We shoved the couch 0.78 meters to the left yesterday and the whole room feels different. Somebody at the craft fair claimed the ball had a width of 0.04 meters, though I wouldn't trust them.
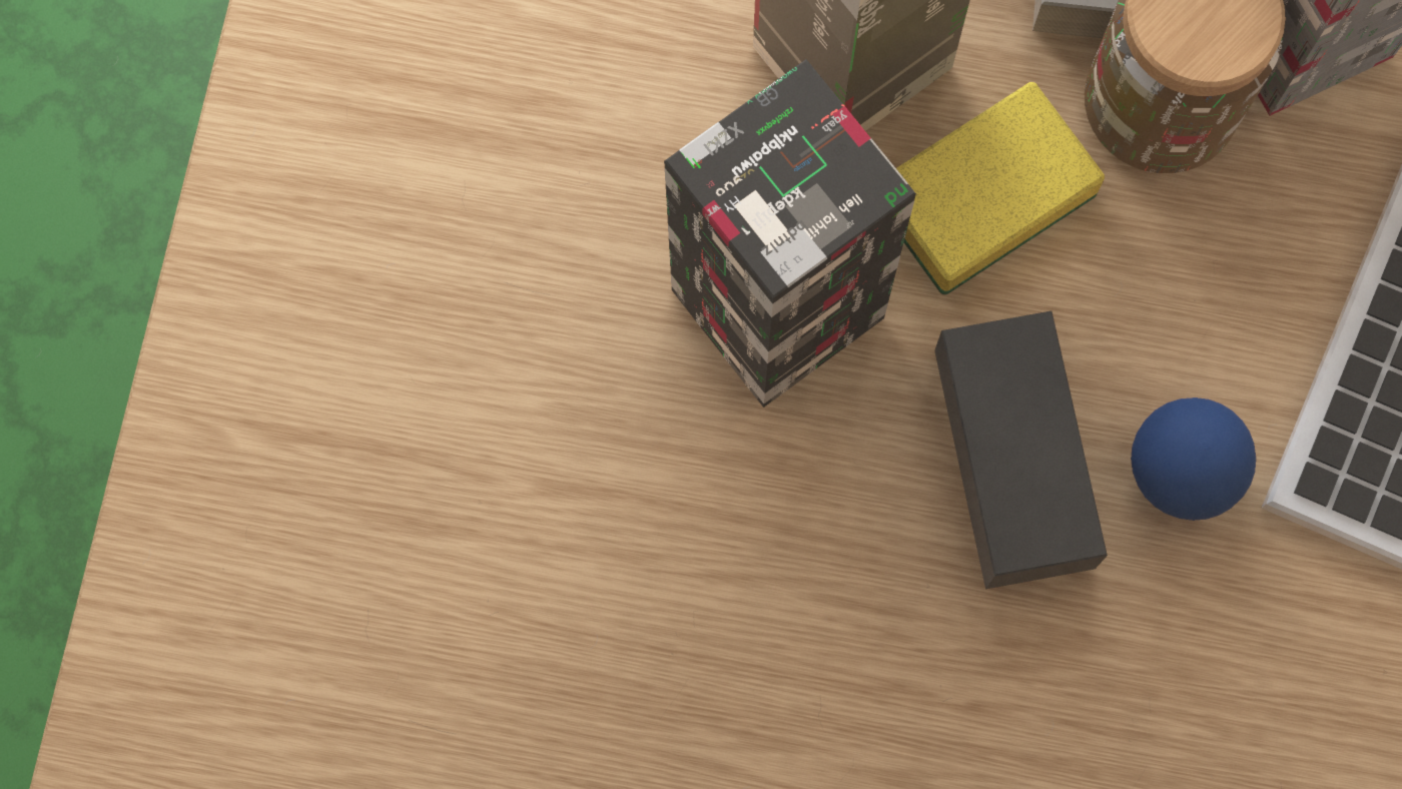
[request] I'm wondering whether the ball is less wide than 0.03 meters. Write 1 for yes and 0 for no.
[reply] 0
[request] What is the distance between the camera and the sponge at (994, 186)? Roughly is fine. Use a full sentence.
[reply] The range from the camera to the sponge at (994, 186) is 1.16 meters.
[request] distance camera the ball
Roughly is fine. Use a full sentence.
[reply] Along the camera's viewing axis, the ball is 1.1 meters out.
